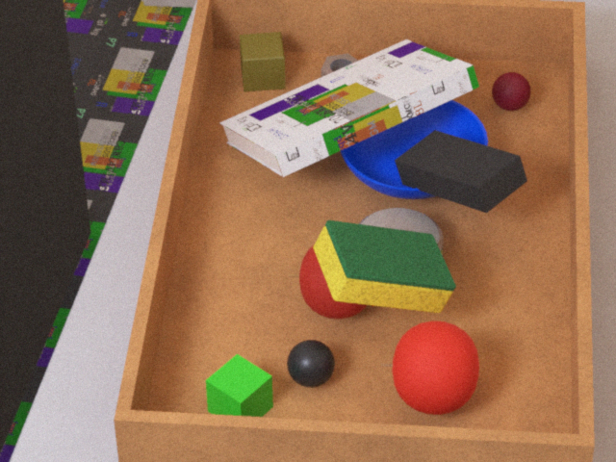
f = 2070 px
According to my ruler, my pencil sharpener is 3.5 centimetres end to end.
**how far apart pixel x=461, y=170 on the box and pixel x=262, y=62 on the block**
30 centimetres

